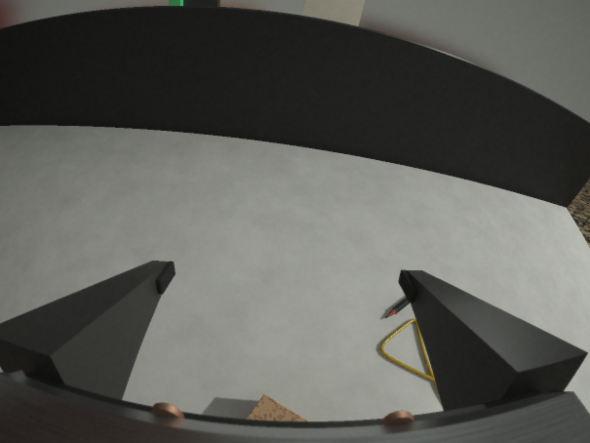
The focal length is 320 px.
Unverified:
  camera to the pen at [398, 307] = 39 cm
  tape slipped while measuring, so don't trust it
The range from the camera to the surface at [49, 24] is 46 cm.
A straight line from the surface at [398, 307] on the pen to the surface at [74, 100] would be 83 cm long.
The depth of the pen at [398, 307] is 45 cm.
